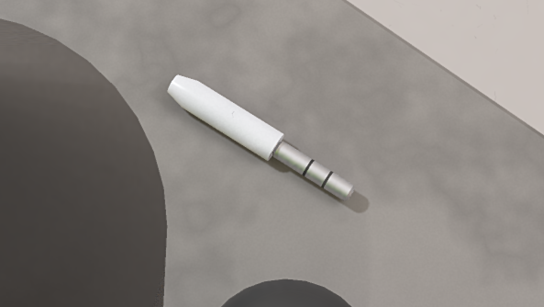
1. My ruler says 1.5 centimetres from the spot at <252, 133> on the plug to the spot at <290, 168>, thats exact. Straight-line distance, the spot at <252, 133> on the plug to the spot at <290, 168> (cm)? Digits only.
1.5
